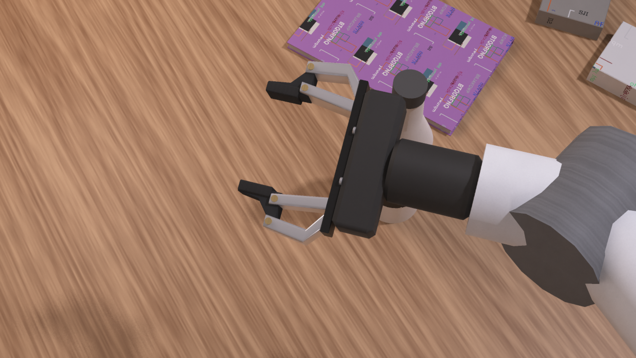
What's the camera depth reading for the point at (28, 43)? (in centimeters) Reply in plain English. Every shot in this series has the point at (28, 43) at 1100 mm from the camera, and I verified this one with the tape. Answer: The depth is 110 centimetres.
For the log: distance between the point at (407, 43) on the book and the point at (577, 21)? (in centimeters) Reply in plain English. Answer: Straight line: 22.4 centimetres.
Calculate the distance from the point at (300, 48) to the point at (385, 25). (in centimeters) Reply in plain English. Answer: It comes to 11.7 centimetres.
